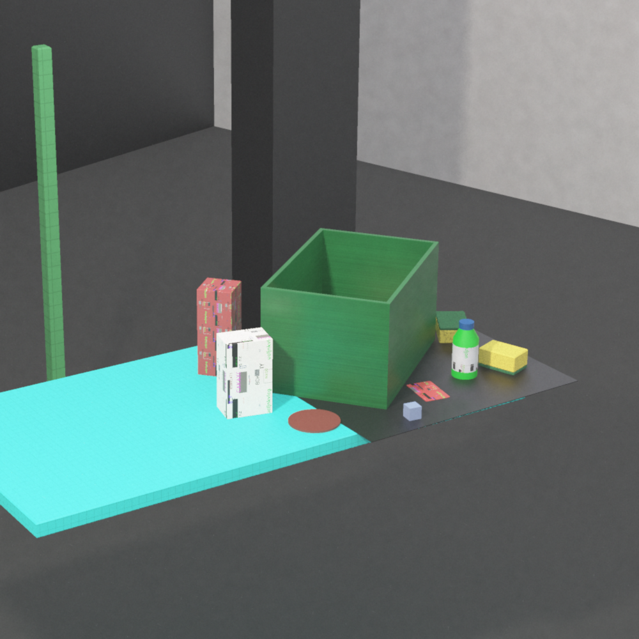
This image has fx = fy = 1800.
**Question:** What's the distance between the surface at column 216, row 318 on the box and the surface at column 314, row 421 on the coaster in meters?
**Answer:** 0.32

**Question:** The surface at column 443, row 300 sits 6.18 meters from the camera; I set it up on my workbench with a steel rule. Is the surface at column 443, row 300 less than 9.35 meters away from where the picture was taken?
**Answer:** yes

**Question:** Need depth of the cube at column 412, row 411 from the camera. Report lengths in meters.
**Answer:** 3.45

